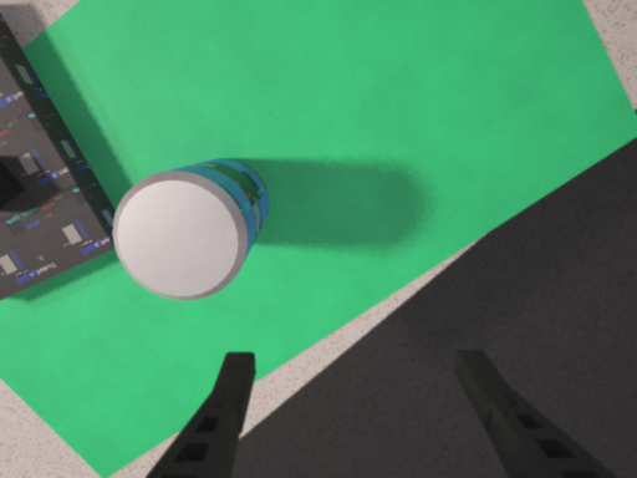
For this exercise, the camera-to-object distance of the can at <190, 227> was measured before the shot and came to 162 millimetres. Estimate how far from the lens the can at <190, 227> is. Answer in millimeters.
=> 162
